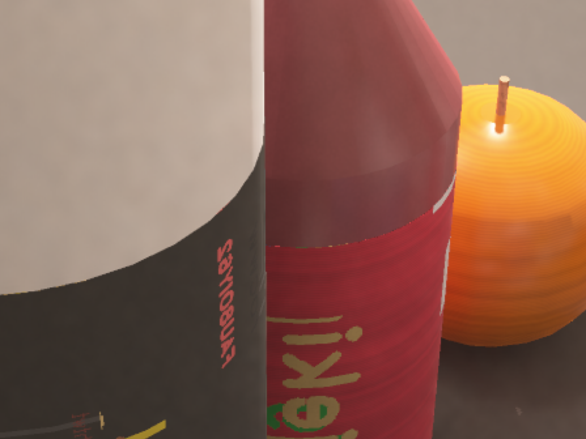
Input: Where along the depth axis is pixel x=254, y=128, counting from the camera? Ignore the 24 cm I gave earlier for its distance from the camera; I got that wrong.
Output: around 20.7 cm
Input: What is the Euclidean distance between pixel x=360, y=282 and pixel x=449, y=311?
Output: around 8.5 cm
